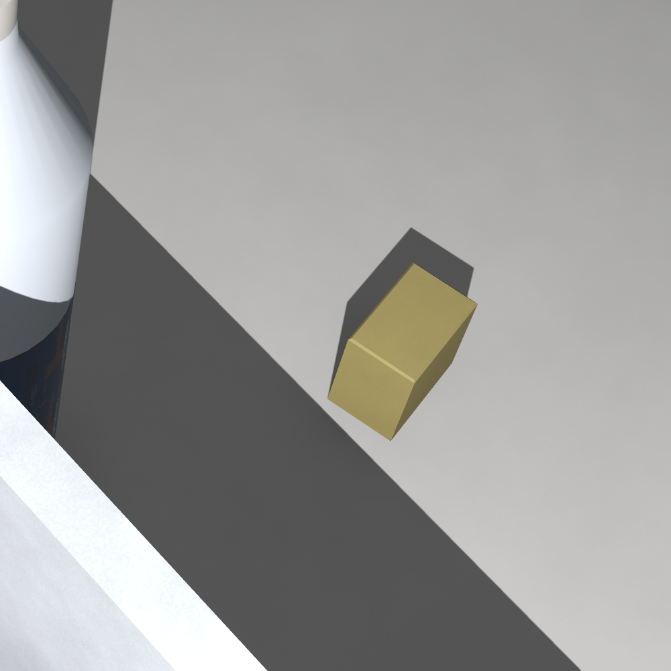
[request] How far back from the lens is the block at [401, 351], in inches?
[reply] 34.1 inches
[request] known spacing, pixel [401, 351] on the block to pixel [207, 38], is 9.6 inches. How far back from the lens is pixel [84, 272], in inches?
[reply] 36.4 inches
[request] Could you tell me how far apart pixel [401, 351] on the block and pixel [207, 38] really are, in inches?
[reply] 9.6 inches
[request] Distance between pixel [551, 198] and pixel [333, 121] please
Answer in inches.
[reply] 4.7 inches
